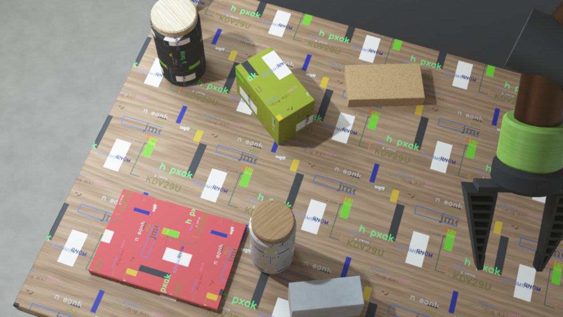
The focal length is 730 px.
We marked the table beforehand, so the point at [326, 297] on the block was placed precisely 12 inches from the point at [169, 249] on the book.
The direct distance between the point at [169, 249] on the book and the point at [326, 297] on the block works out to 12 inches.
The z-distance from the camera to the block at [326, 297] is 48.1 inches.
